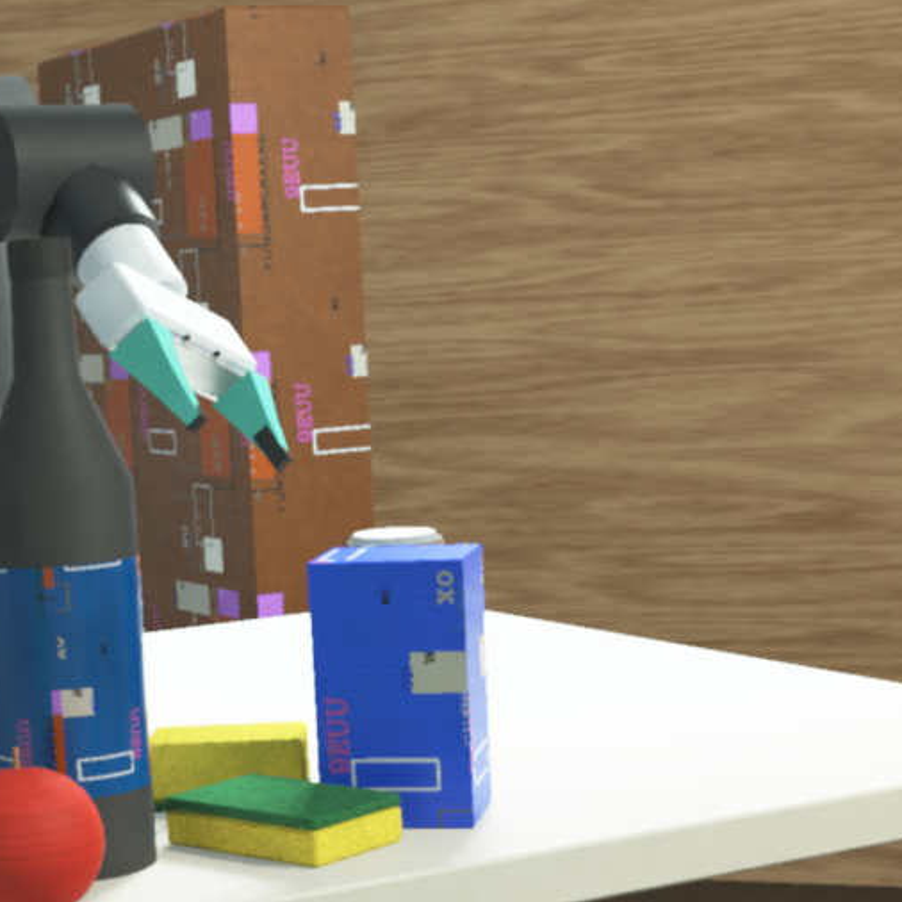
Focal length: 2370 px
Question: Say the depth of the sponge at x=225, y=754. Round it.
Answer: roughly 125 cm

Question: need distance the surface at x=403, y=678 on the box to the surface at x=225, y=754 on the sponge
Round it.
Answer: roughly 12 cm

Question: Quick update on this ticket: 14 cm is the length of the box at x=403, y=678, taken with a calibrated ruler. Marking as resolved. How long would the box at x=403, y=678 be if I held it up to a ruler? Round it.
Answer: 14 cm

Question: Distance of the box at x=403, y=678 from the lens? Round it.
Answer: roughly 118 cm

